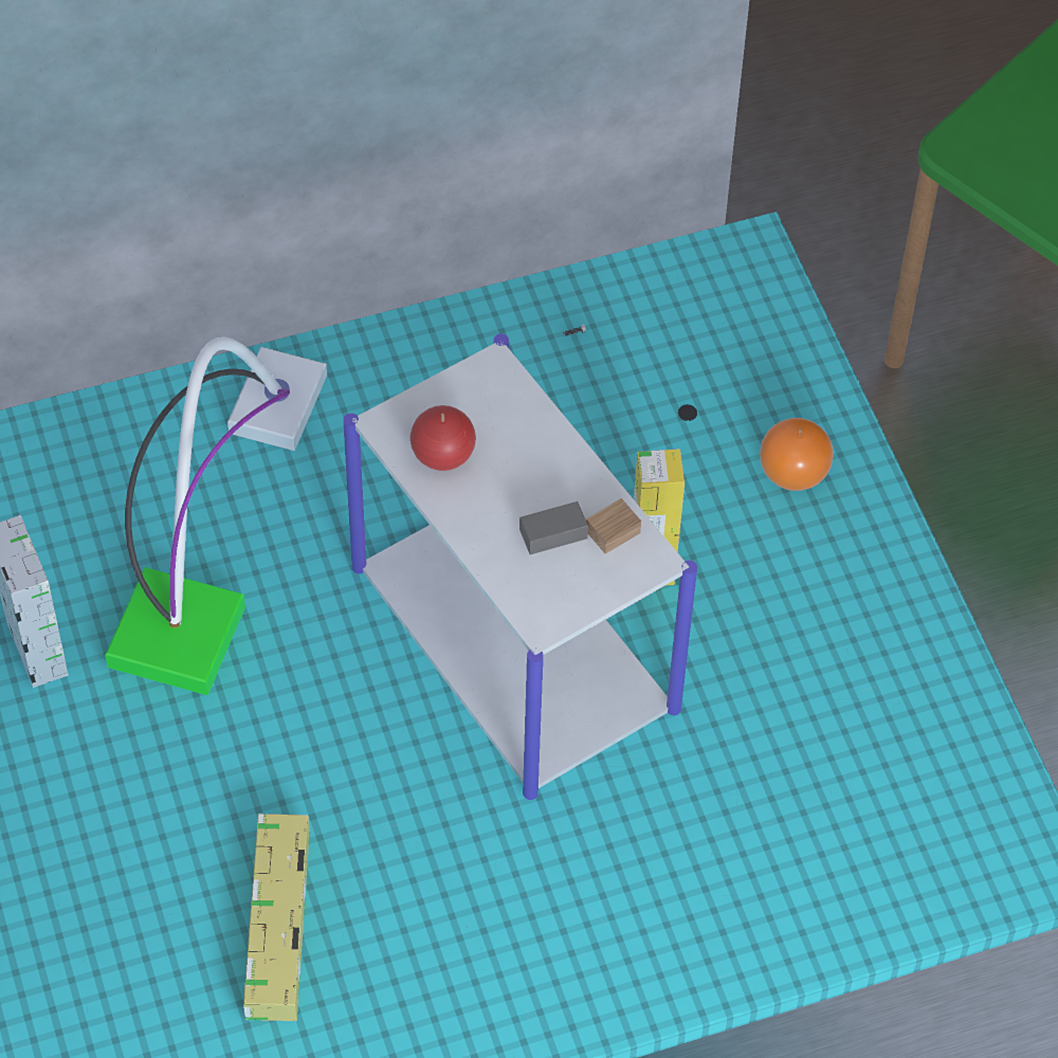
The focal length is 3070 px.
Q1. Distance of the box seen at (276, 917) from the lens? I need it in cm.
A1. 299 cm

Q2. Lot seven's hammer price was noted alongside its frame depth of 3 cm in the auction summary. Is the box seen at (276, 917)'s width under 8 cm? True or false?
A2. True

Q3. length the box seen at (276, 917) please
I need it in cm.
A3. 21 cm

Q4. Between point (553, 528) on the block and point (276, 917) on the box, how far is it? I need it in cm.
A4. 47 cm

